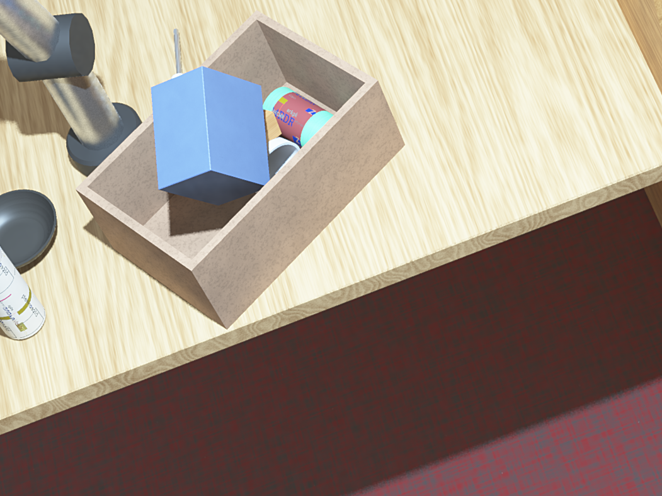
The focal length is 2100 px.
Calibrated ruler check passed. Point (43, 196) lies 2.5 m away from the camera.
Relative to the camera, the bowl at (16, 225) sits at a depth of 2.52 m.
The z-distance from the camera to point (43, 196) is 2.5 m.
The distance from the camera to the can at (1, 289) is 2.34 m.
